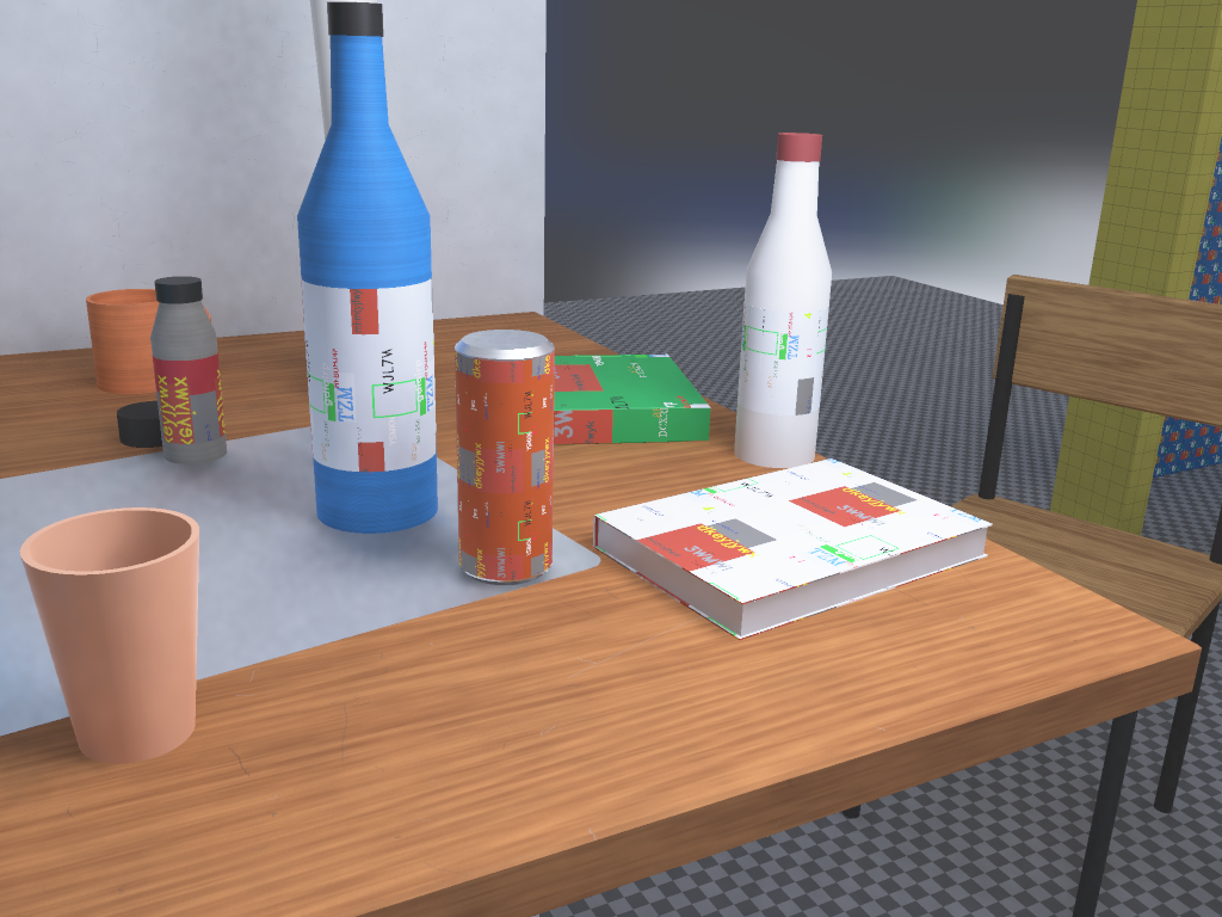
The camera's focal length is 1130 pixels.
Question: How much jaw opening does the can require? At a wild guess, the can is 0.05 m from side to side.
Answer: approximately 0.051 m

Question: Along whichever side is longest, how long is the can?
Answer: approximately 0.139 m

